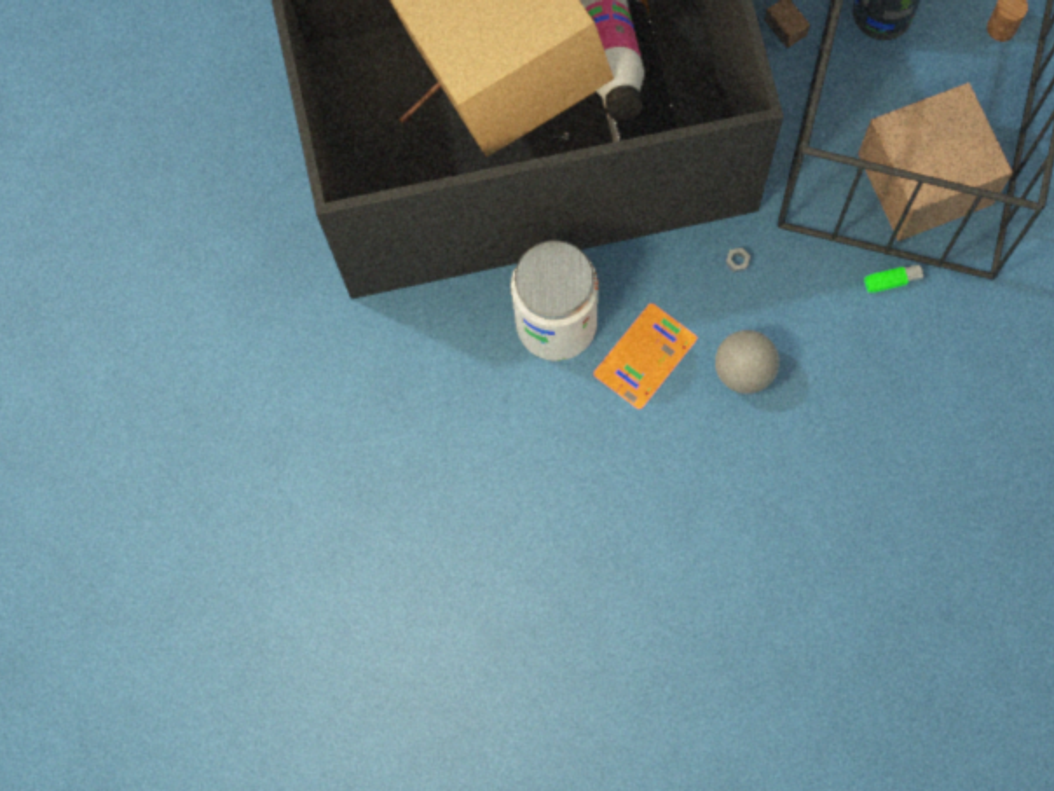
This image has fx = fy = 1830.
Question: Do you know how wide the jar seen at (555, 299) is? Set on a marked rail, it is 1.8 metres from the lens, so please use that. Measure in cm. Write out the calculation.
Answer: Distance = 180.0 cm (given)
Endpoints: (513, 300), (595, 300)
Apparent size = 595 - 513 = 82 px
Actual size = distance * apparent size / focal length = 180.0 * 82 / 1830 = 8.1 cm
